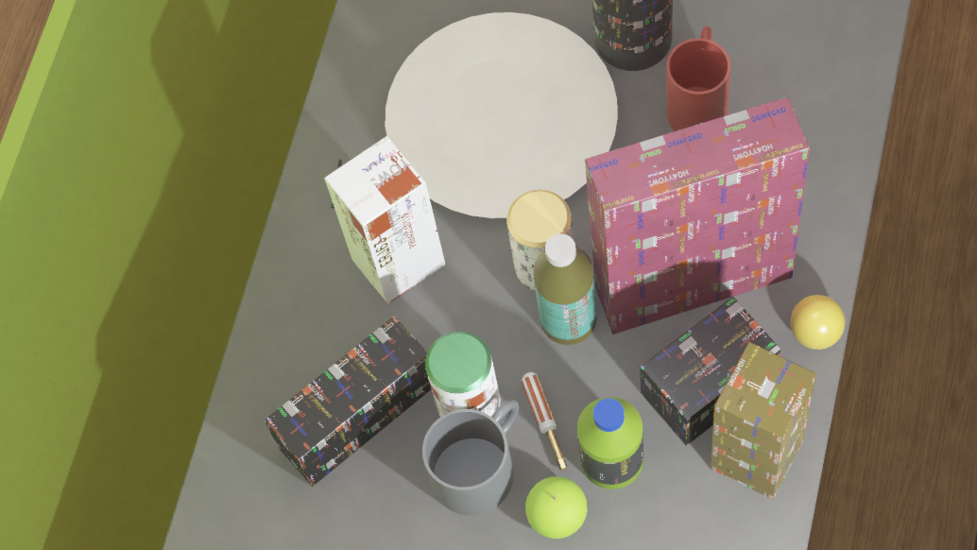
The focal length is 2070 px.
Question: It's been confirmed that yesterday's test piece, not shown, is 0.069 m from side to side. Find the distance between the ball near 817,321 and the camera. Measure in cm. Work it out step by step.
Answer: Actual size ≈ 5.4 cm
Edges: (791, 322), (844, 322)
Apparent size = 844 - 791 = 53 px
Depth = focal length × actual size / apparent size = 2070 × 5.4 / 53 = 210.9 cm
